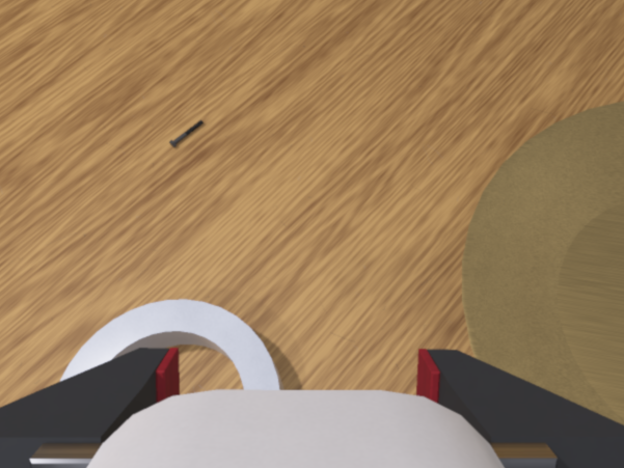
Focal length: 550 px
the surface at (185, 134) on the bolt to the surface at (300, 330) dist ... 15.1 cm
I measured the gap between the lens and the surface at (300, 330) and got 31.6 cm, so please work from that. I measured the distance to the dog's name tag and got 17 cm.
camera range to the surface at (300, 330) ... 31.6 cm
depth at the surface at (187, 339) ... 30.9 cm
